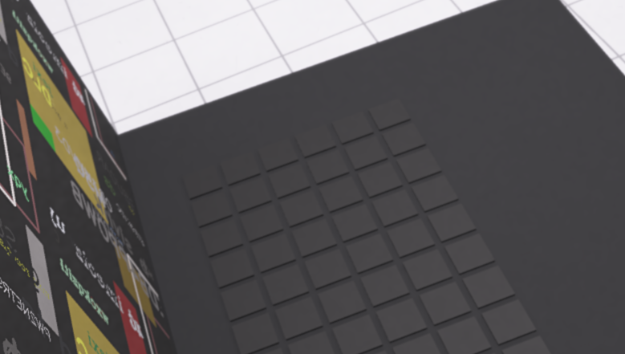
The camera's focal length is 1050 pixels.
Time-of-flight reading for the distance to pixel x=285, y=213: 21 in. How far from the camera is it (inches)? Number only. 21
